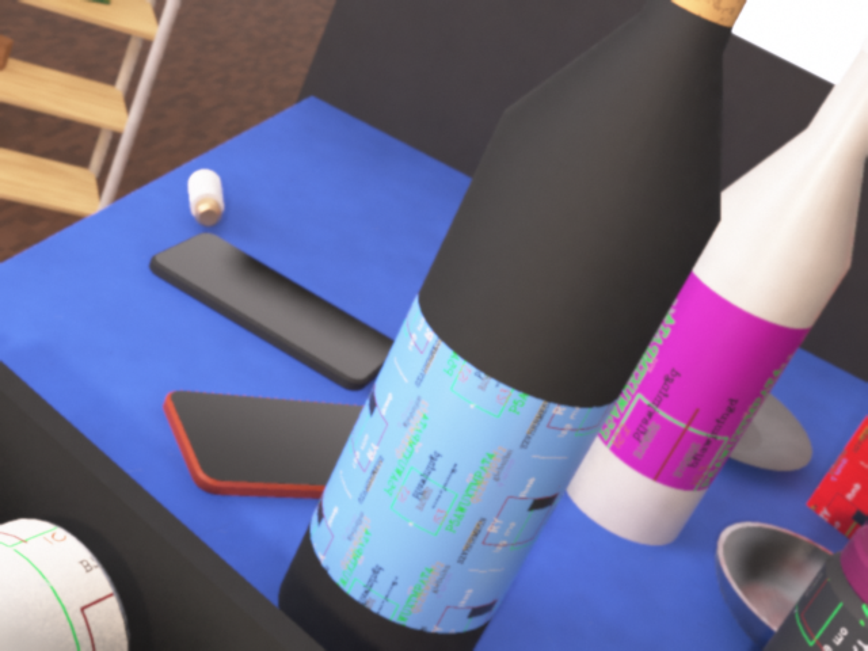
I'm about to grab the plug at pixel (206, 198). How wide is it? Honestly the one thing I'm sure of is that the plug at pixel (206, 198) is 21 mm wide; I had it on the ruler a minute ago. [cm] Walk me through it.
True size = 2.1 cm (from the question)
No estimate is needed, so the answer is 2.1 cm.
